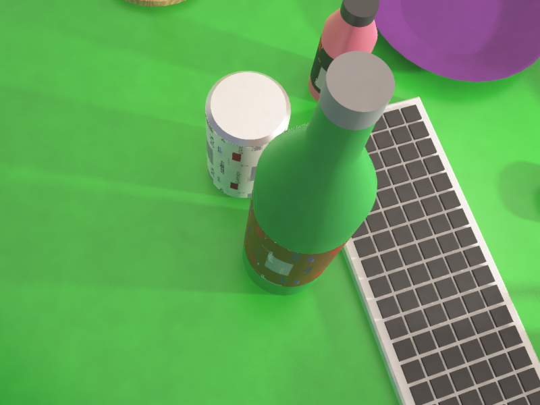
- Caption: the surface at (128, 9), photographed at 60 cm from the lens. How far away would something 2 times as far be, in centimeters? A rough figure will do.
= 120
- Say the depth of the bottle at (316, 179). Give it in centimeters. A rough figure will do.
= 31
